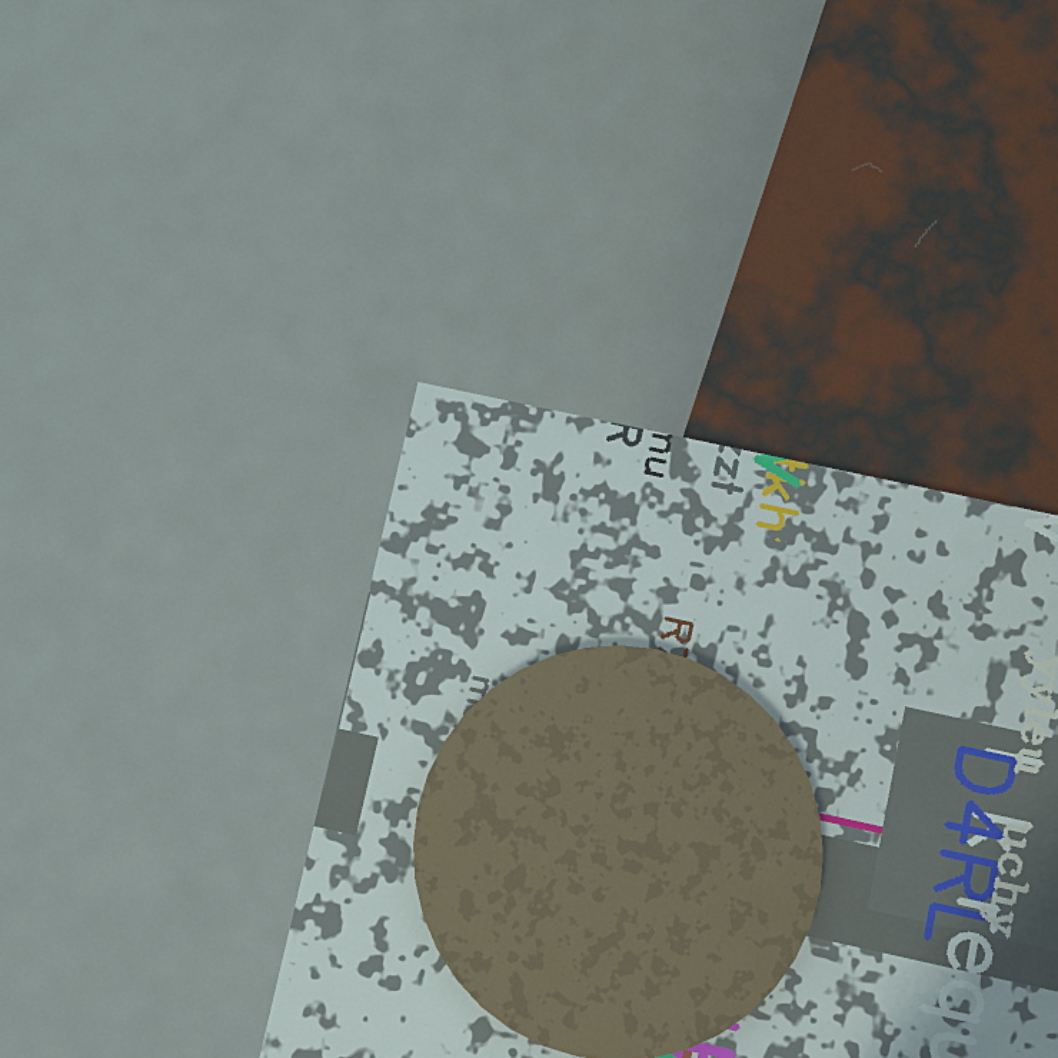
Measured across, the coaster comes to 8.7 cm.
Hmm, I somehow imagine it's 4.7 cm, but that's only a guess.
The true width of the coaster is 8.7 cm.
